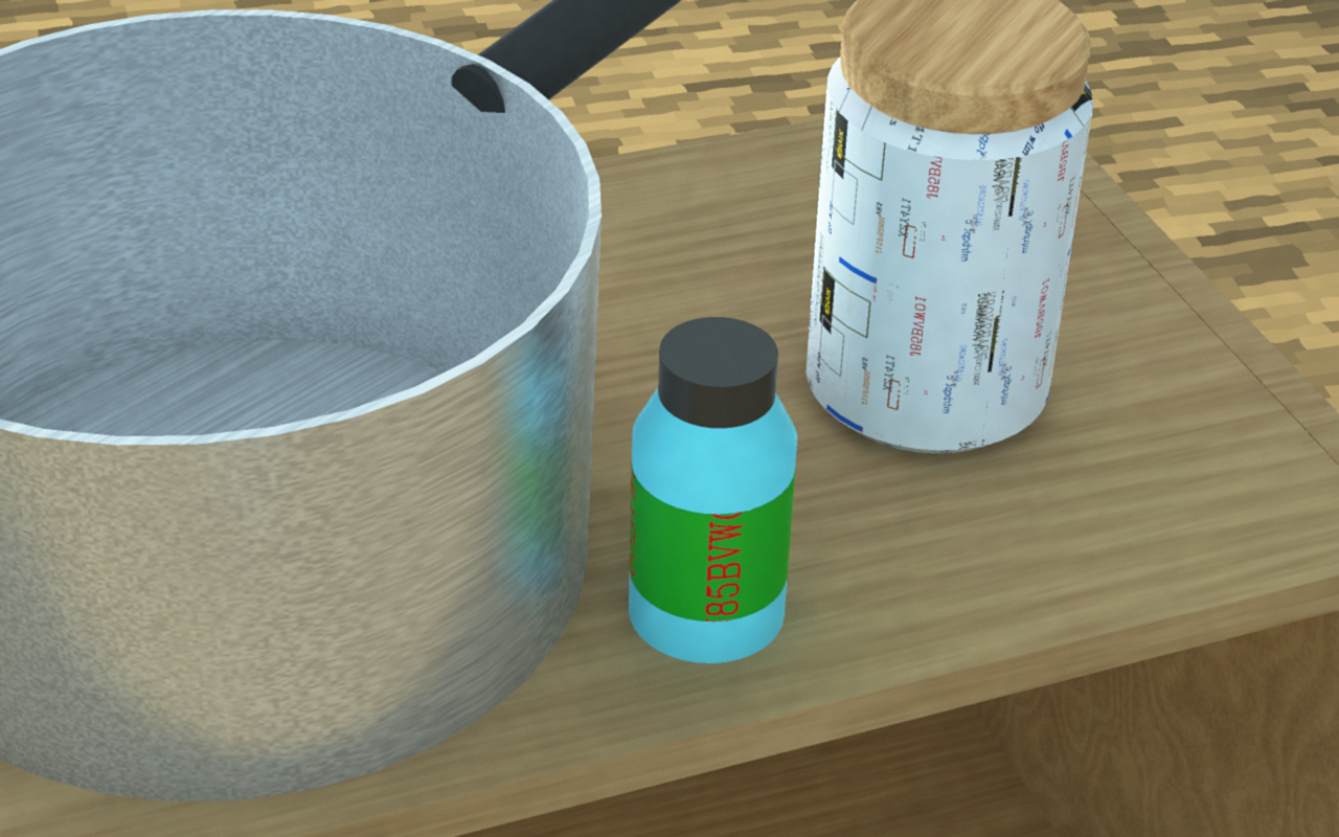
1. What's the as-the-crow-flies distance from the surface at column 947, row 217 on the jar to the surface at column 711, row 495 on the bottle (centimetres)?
Around 11.2 centimeters
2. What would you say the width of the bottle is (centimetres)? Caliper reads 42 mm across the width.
4.2 centimeters
